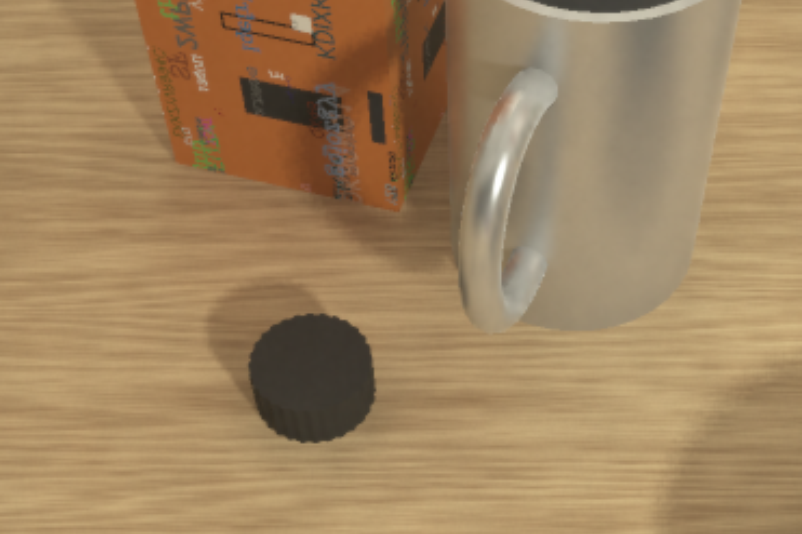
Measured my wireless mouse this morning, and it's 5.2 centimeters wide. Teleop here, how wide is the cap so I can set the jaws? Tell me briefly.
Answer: 3 centimeters, roughly.
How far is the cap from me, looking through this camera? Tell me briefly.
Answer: 33.5 centimeters or so.
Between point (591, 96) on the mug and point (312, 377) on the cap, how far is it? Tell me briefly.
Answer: Approximately 9.8 centimeters.
